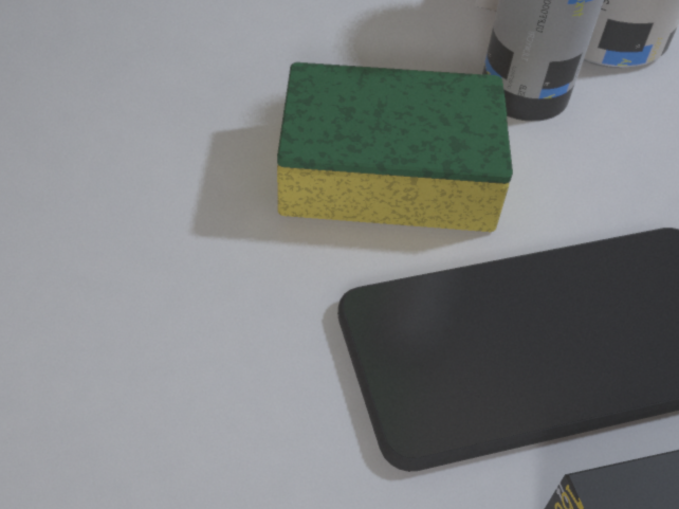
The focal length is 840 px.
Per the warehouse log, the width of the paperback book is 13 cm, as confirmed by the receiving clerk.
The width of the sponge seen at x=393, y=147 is 9.4 cm.
